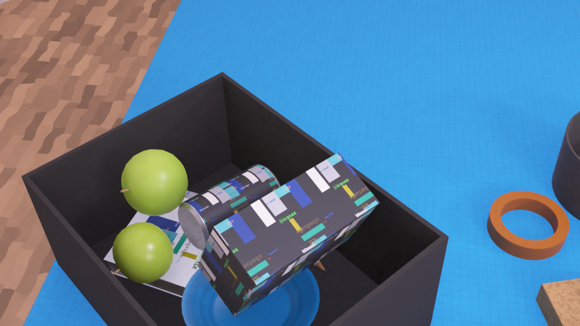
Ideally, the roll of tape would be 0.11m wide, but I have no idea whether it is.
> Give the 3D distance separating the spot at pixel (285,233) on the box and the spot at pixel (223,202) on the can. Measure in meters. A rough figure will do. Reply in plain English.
Somewhere around 0.15m.
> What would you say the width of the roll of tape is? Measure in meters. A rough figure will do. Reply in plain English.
Roughly 0.1m.
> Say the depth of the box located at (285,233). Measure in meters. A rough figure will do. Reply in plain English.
Around 0.71m.
